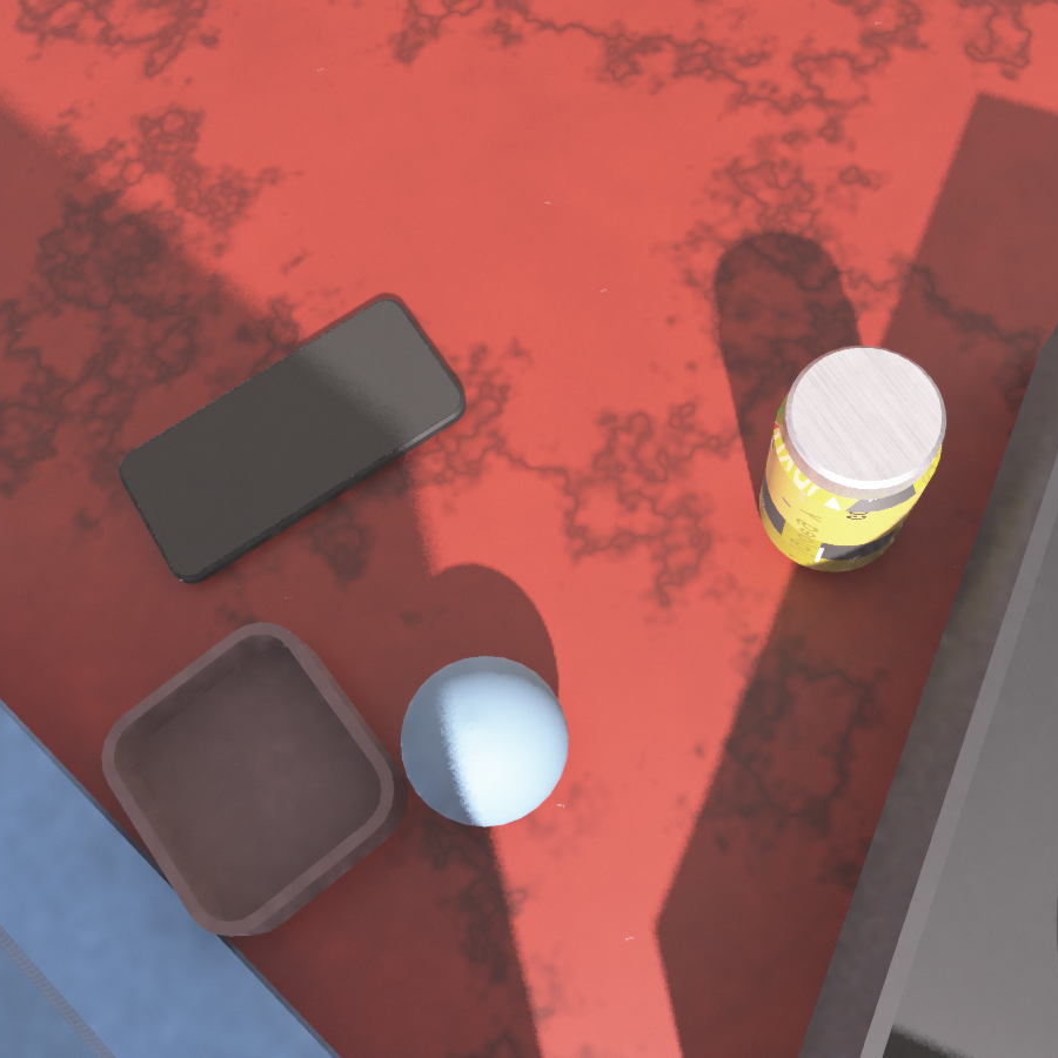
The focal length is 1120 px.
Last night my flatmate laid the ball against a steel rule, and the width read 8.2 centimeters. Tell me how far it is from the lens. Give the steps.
True span = 8.2 cm (given)
Opposite edges: (424, 800), (543, 681)
Apparent span = √((543 − 424)² + (800 − 681)²) = 168 px
Distance from the camera = focal length × true span ÷ apparent span = 1120 × 8.2 ÷ 168 = 54.7 cm
